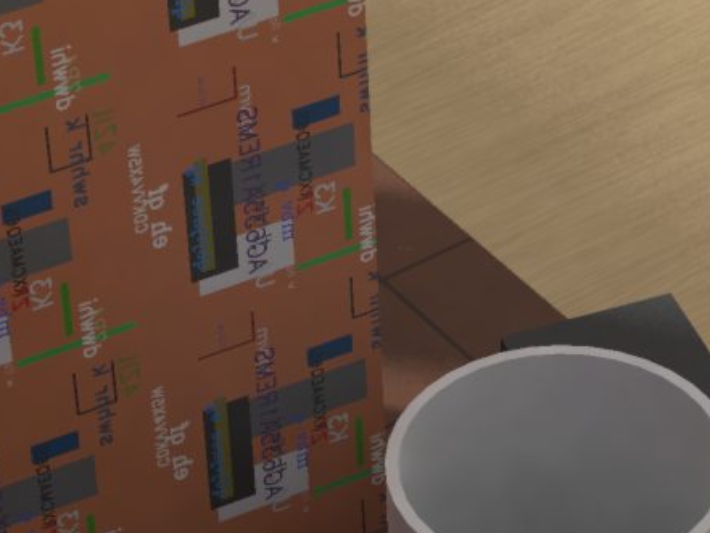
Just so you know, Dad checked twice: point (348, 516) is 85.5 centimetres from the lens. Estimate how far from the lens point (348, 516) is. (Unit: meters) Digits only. 0.855
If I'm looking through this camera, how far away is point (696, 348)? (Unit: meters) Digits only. 0.844
